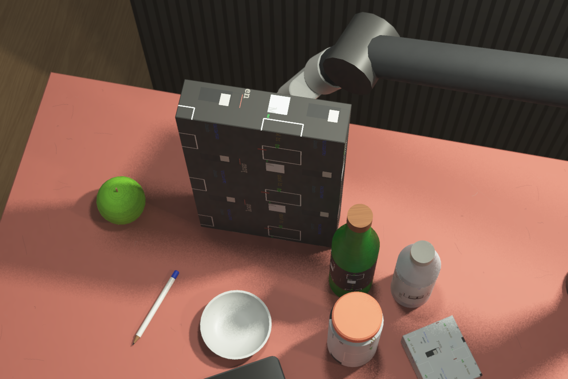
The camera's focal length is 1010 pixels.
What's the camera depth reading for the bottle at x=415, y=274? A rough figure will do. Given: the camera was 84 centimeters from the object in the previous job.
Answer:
127 centimeters
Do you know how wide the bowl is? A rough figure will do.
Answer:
9 centimeters
